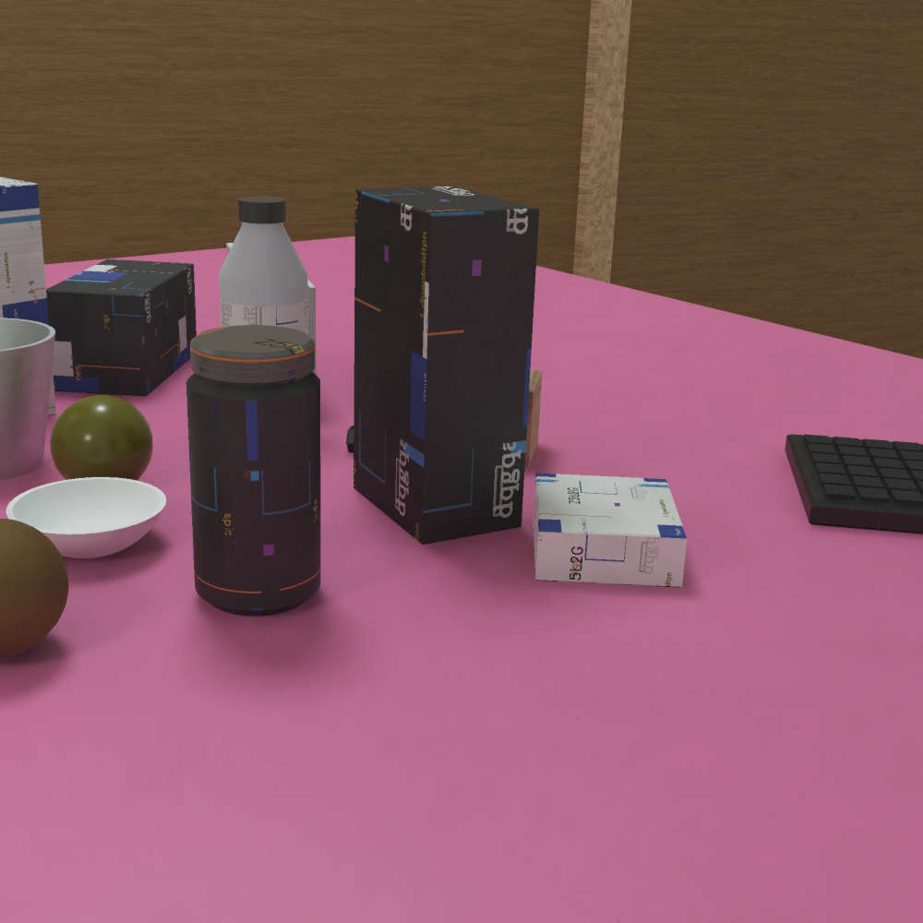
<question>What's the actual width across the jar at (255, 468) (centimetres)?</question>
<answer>Roughly 5.8 cm.</answer>
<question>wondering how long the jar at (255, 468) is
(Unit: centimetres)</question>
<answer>Roughly 13.3 cm.</answer>
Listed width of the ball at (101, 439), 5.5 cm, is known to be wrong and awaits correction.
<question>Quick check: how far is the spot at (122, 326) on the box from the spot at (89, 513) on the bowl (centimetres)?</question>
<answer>Roughly 24.9 cm.</answer>
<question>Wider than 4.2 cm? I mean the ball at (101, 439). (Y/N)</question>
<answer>Y.</answer>
